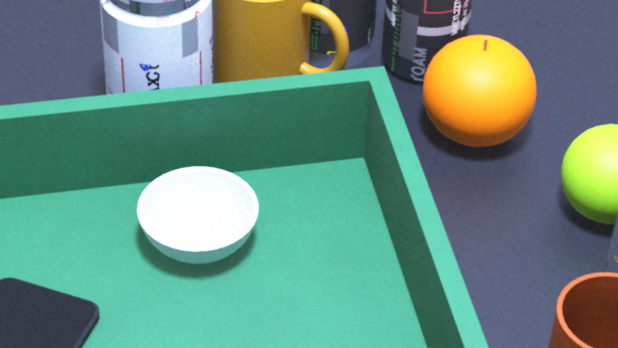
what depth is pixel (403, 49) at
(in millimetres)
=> approximately 1183 mm
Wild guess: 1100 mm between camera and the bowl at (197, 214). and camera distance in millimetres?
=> approximately 1082 mm
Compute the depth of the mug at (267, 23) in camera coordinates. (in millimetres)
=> approximately 1123 mm
